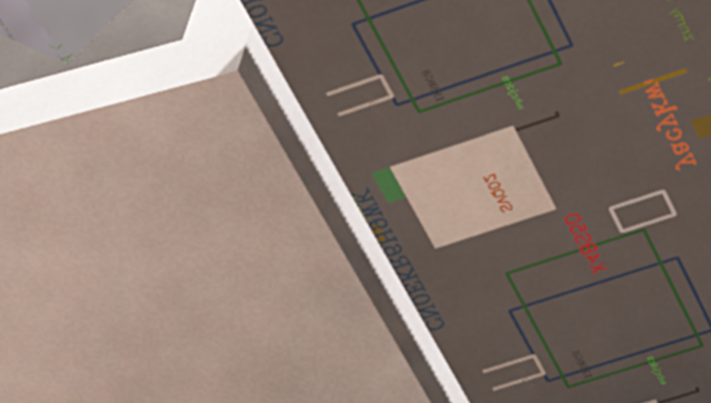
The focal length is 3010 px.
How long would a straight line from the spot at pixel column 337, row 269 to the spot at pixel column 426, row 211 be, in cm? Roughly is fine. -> 3 cm
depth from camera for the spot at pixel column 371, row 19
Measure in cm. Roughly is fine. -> 42 cm
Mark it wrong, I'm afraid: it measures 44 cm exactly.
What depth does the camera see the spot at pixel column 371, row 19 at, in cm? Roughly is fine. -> 44 cm
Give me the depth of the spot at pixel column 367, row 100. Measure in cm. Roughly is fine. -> 45 cm
